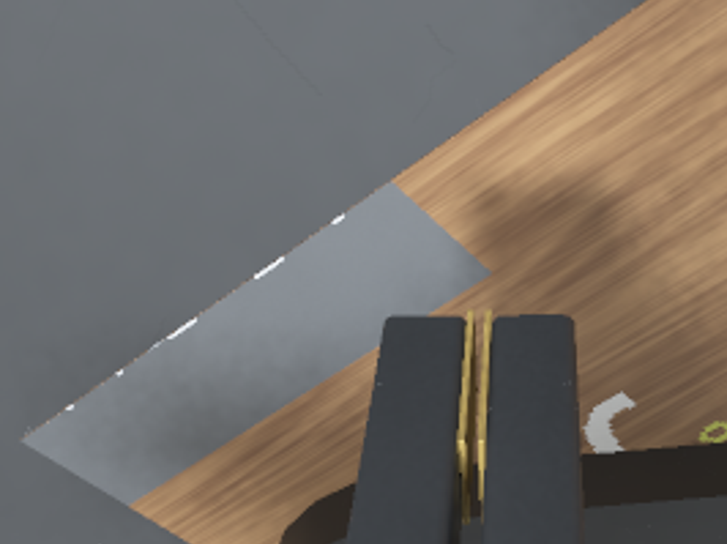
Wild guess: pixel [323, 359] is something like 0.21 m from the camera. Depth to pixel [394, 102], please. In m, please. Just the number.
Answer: 0.138
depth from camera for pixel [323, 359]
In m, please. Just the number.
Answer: 0.171
